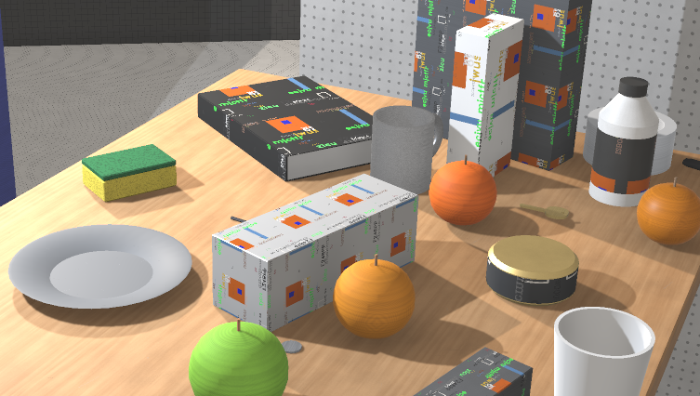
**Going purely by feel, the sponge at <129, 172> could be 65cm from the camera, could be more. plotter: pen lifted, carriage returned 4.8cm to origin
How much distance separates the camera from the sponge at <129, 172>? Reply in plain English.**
Around 131cm.

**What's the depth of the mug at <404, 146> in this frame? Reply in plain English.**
Roughly 132cm from the viewpoint.

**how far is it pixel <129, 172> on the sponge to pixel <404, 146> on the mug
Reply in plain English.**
My estimate is 29cm.

